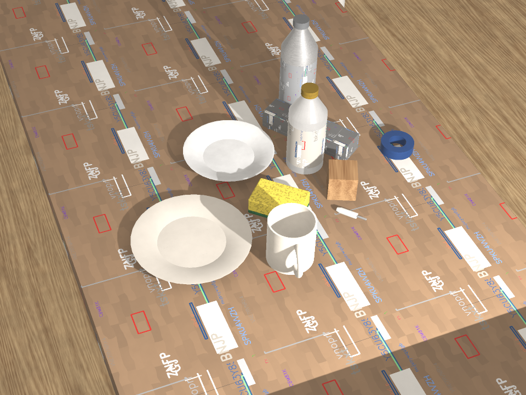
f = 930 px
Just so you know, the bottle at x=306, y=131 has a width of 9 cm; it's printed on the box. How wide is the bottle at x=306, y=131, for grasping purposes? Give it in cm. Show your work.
Real size: about 9.0 cm (as stated)
Answer: 9.0 cm
